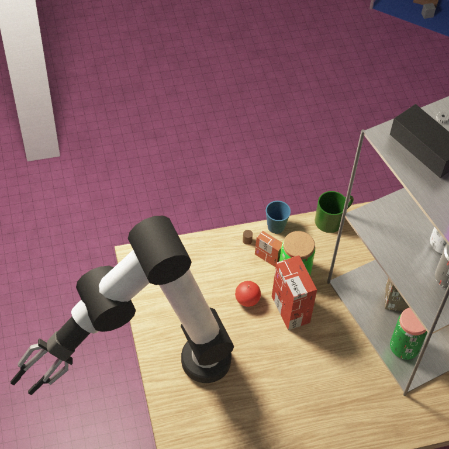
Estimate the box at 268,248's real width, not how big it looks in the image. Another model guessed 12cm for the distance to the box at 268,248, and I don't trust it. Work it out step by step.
Depth ≈ 267.9 cm
Edges: (256, 241), (279, 255)
Apparent size = sqrt((279 - 256)^2 + (255 - 241)^2) = 27 px
Focal length ≈ 1010 px
Physical size = depth * apparent size / focal length = 267.9 * 27 / 1010 = 7.2 cm
